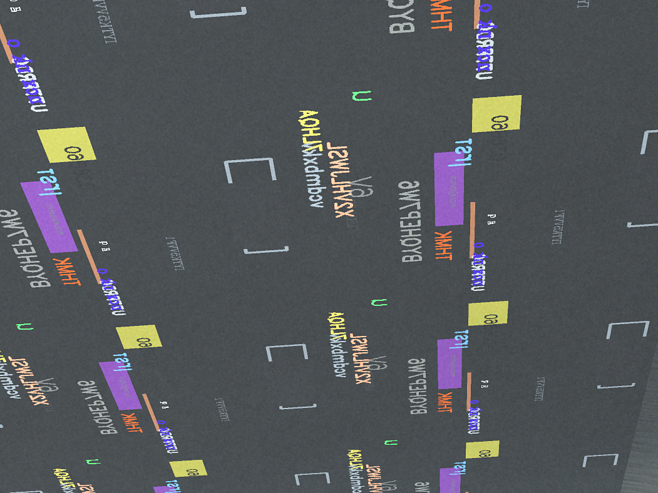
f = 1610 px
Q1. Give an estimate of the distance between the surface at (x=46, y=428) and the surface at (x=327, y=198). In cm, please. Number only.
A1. 12

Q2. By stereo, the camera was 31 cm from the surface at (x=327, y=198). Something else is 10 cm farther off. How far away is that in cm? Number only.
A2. 41

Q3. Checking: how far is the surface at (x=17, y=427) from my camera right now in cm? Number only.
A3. 40

